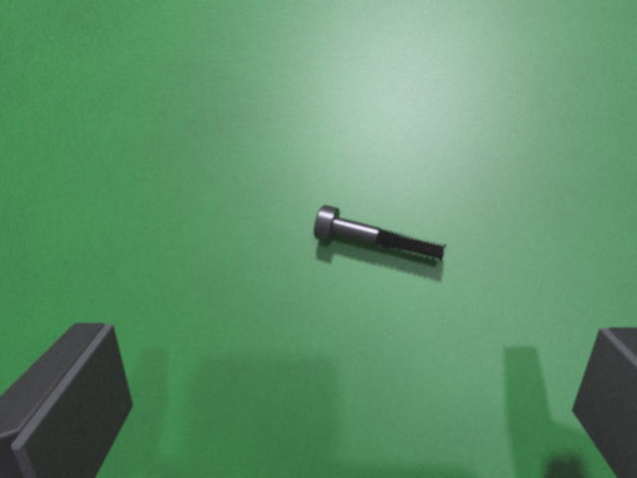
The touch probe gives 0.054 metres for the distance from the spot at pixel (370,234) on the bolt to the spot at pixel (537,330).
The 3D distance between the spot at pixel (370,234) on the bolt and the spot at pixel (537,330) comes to 0.054 metres.
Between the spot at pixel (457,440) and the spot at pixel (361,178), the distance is 0.083 metres.
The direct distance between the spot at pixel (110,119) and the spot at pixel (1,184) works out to 0.05 metres.
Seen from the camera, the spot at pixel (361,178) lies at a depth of 0.142 metres.
